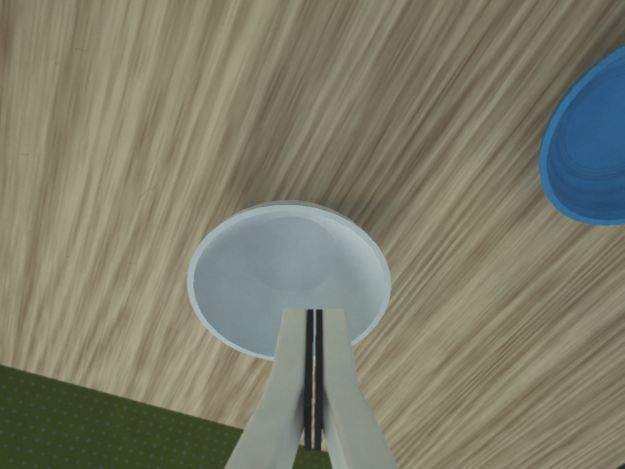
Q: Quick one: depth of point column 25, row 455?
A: Roughly 52.6cm.
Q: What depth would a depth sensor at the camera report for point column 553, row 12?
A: 16.5cm or so.
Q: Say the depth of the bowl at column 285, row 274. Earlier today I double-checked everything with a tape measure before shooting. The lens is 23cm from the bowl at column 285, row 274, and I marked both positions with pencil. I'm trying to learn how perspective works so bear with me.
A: 23cm.
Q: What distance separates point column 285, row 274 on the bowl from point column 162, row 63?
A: Straight line: 12cm.
